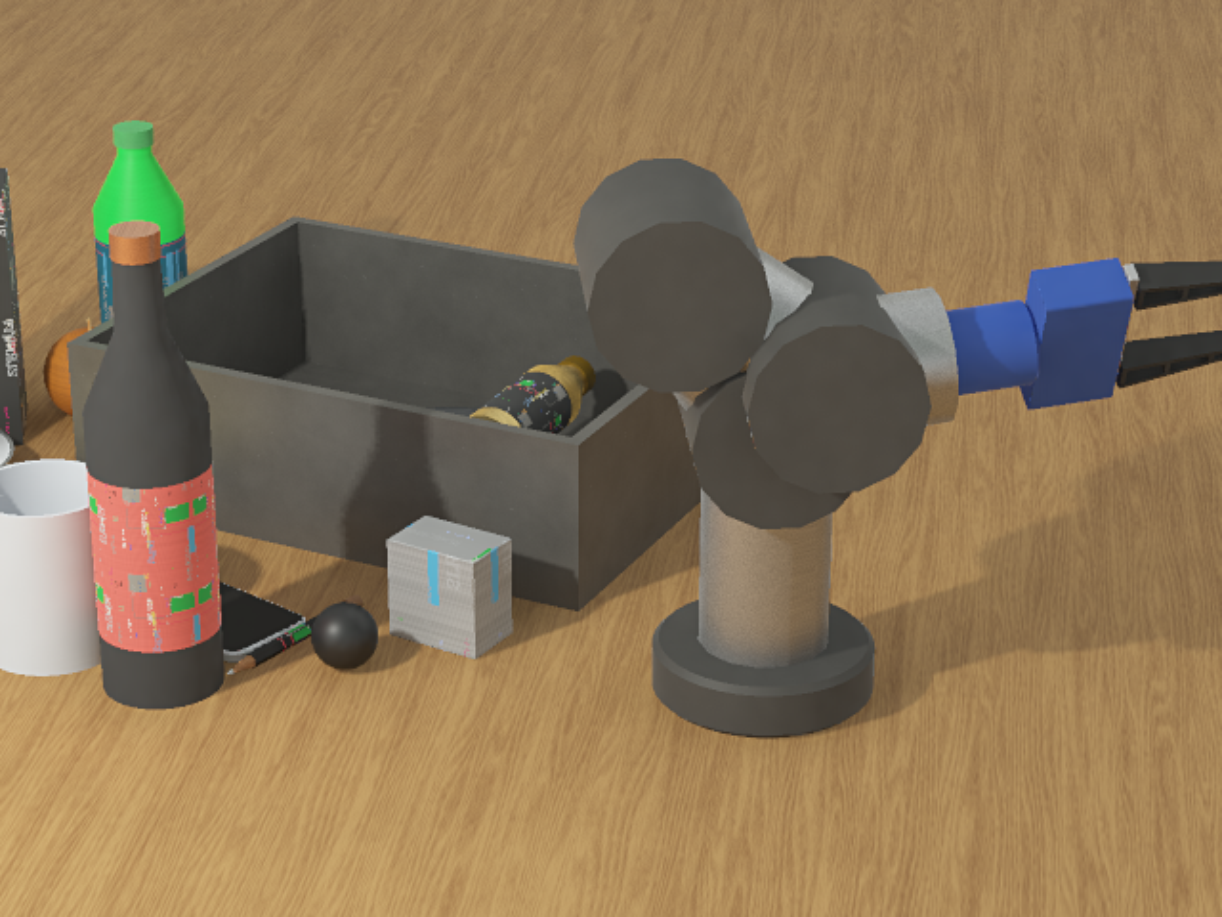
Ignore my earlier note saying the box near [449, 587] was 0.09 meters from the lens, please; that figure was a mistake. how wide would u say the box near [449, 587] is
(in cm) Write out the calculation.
Depth: about 191.0 cm
Endpoints: (388, 587), (510, 587)
Span in the image = 510 - 388 = 122 px
Focal length: about 2970 px
True span = depth * span in the image / focal length = 191.0 * 122 / 2970 = 7.8 cm
